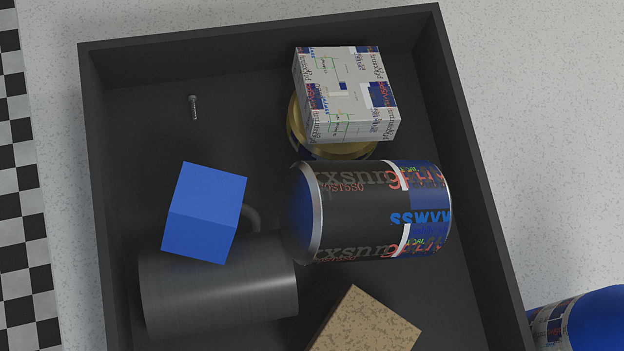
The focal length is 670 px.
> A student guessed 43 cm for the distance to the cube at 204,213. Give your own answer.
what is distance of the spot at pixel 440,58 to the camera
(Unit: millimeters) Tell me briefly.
Maybe 569 mm.
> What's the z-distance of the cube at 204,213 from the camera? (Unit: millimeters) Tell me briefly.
456 mm from the camera.
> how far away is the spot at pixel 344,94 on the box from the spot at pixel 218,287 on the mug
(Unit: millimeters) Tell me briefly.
About 179 mm apart.
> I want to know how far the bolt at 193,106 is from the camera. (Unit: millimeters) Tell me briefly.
I'd say 594 mm.
